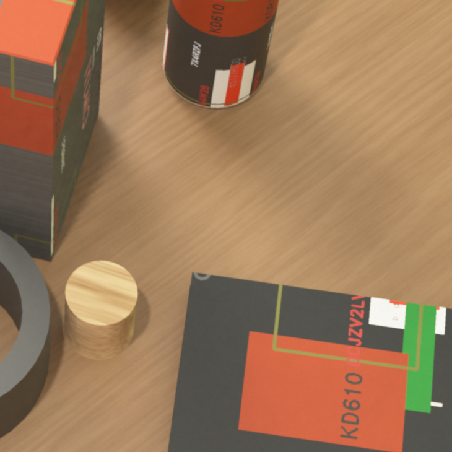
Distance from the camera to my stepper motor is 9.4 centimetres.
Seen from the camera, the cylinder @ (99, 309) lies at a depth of 83.8 centimetres.
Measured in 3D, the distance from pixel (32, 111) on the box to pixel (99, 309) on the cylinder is 11.2 centimetres.
